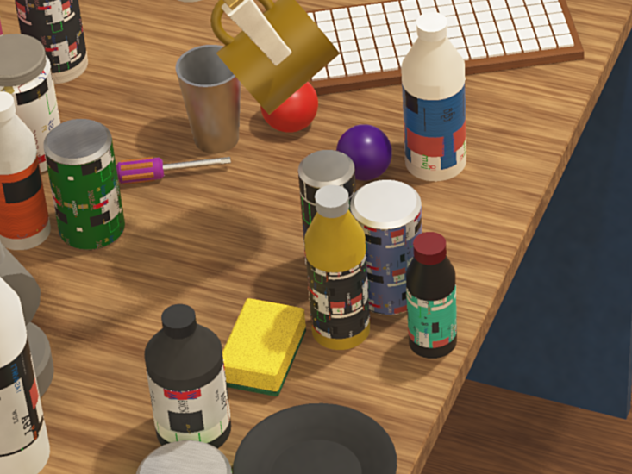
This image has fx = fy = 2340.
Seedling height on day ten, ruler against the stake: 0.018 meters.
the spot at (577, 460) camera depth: 3 meters
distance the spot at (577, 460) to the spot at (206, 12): 0.8 meters
